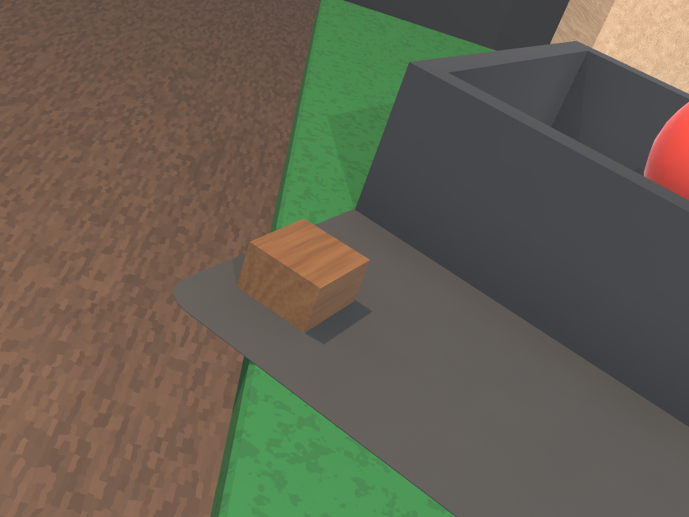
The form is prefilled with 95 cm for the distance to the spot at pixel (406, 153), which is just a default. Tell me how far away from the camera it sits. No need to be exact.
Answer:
around 37 cm
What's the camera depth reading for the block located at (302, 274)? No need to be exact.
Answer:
around 29 cm
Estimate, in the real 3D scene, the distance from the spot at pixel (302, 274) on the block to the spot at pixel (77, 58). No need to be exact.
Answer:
around 194 cm
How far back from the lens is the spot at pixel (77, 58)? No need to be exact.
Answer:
around 204 cm
